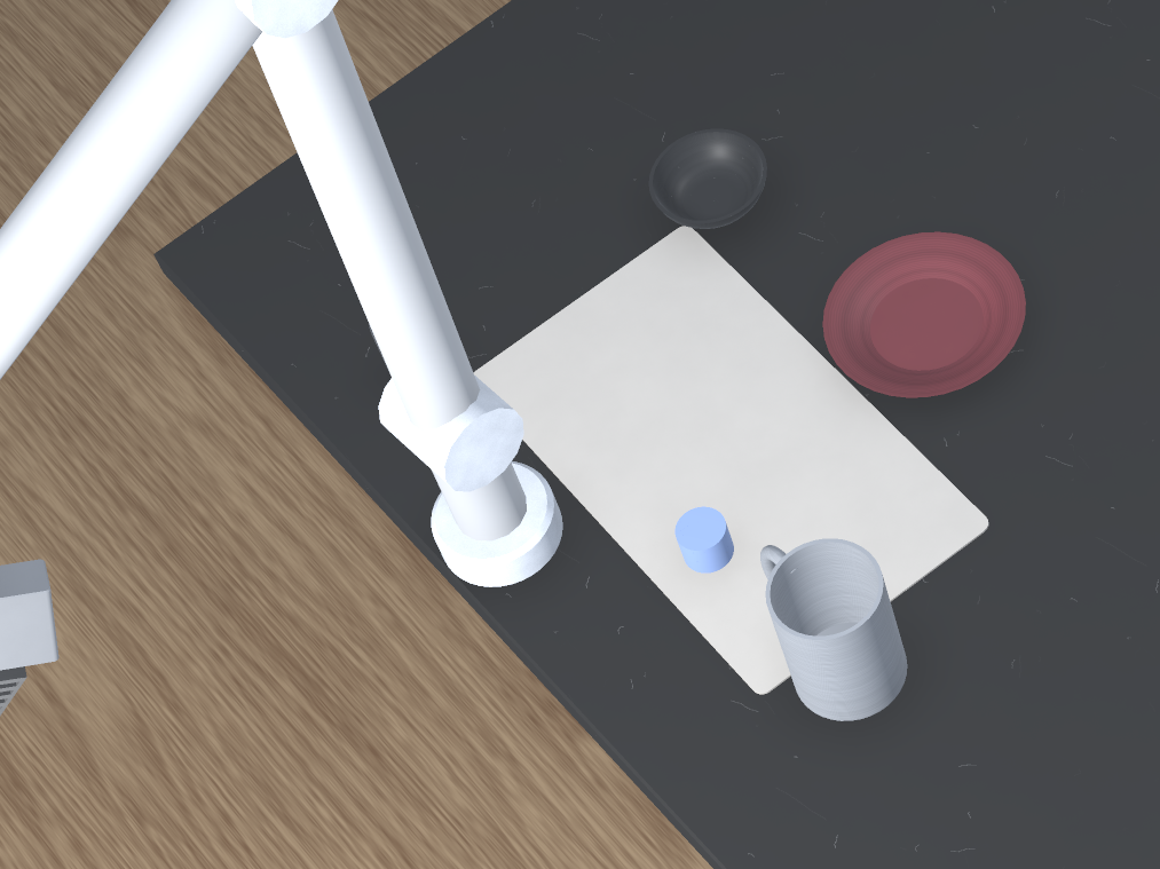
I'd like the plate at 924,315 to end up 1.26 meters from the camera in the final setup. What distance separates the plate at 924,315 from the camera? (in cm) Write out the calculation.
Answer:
True size ~ 14.5 cm
Edge pixels: (828, 346), (1020, 282)
Apparent size = sqrt((1020 - 828)**2 + (346 - 282)**2) = 202 px
Focal length ~ 3570 px
Depth = focal length * true size / apparent size = 3570 * 14.5 / 202 = 256.3 cm
